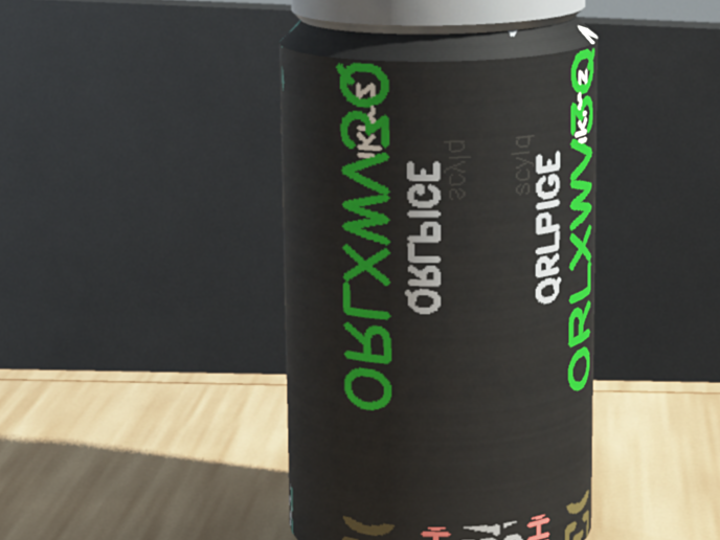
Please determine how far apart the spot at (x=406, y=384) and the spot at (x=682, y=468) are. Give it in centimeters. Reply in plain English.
A string stretched from the spot at (x=406, y=384) to the spot at (x=682, y=468) would measure 12 cm.

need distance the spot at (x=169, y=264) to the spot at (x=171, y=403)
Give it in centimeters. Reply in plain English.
A straight line from the spot at (x=169, y=264) to the spot at (x=171, y=403) would be 46 cm long.

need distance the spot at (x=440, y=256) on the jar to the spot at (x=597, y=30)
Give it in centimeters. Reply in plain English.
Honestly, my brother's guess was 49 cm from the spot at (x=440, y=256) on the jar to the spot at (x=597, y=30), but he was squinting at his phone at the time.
The Euclidean distance from the spot at (x=440, y=256) on the jar to the spot at (x=597, y=30) measures 51 cm.

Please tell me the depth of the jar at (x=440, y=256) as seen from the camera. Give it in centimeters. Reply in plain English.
In camera coordinates, the jar at (x=440, y=256) has a depth of 46 cm.

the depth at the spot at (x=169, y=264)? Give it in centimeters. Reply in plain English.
The range from the camera to the spot at (x=169, y=264) is 108 cm.

